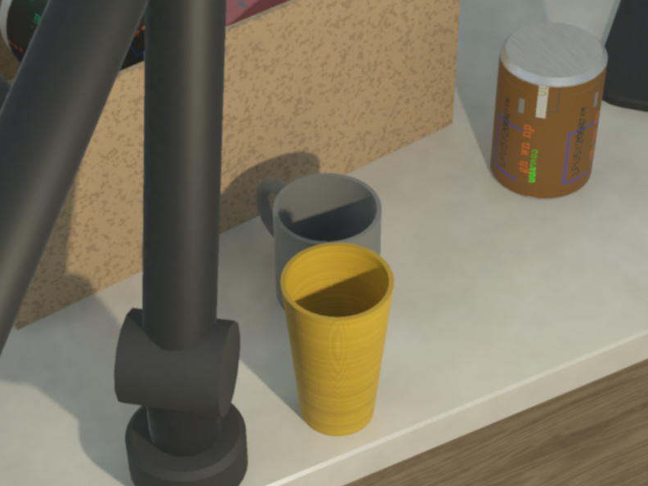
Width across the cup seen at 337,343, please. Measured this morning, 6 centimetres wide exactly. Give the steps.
True size = 6.0 cm (from the question)
So the width is 6.0 cm.
